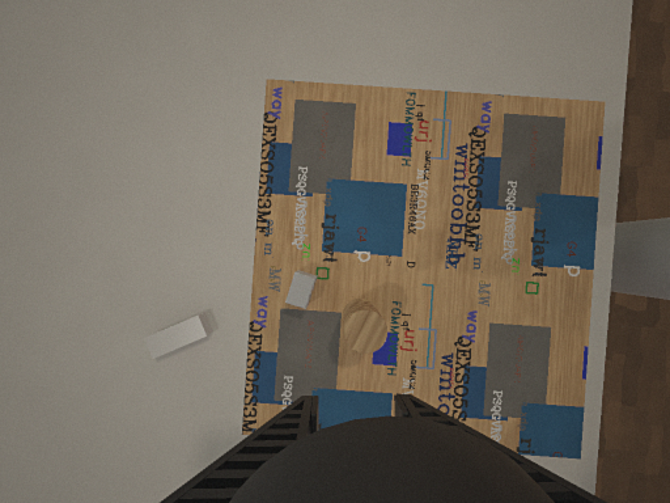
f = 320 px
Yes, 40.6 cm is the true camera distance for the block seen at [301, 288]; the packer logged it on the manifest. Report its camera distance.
40.6 cm.

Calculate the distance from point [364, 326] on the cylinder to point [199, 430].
29.7 cm.

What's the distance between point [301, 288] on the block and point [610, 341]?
152.7 cm.

